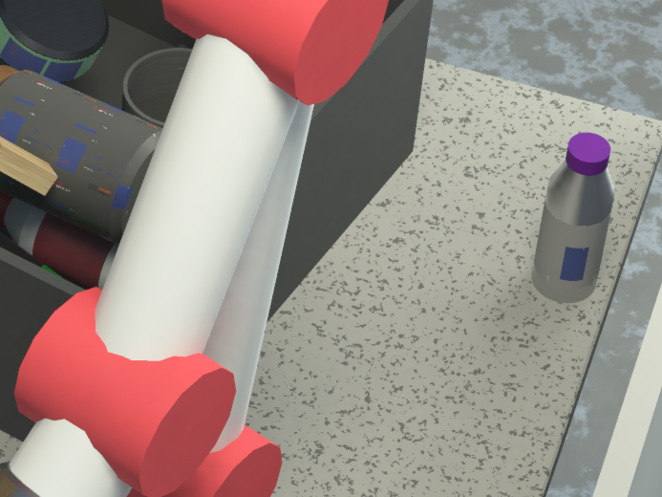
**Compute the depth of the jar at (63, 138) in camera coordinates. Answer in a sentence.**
The camera is separated from the jar at (63, 138) by 2.09 m.

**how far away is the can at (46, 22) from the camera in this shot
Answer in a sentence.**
Seen from the camera, the can at (46, 22) lies at a depth of 2.16 m.

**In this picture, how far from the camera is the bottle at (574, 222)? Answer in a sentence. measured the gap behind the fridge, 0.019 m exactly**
In camera coordinates, the bottle at (574, 222) has a depth of 2.16 m.

